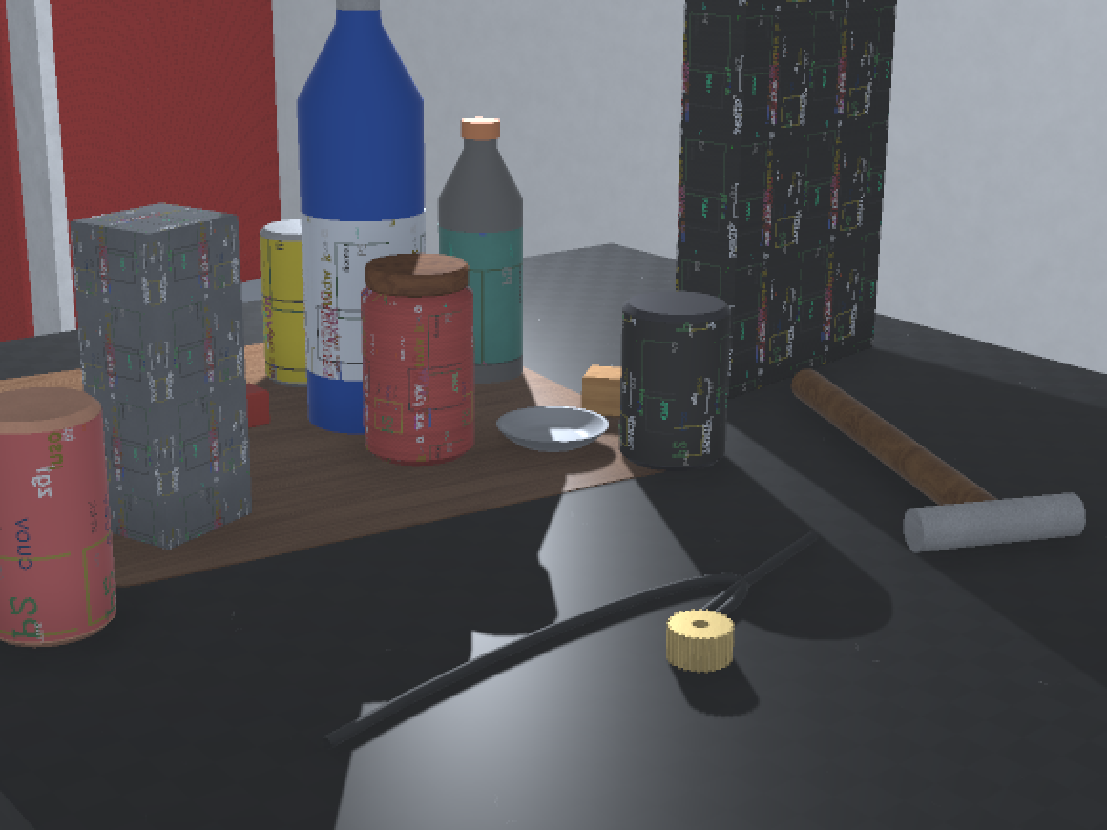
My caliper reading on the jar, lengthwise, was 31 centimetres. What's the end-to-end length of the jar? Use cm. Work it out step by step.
True size ≈ 31.0 cm, as given
So the length is 31.0 cm.
